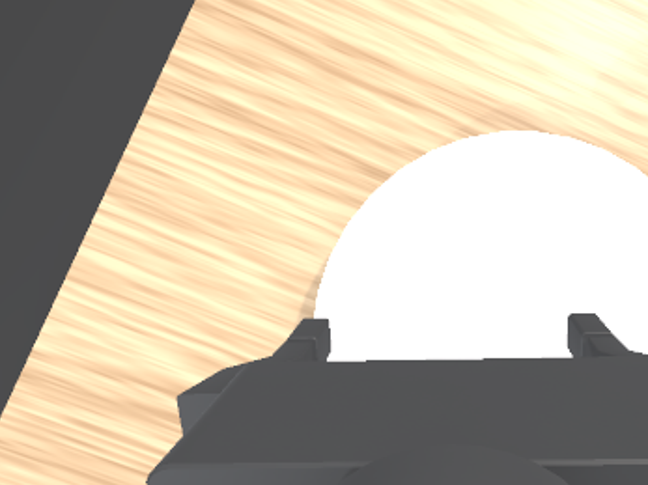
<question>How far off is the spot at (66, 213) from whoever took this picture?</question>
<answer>27 cm</answer>
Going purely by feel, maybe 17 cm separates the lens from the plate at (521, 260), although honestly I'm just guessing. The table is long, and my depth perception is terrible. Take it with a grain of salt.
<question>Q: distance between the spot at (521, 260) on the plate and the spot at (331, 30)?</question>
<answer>14.3 cm</answer>
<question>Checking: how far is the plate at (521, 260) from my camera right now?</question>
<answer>24.2 cm</answer>
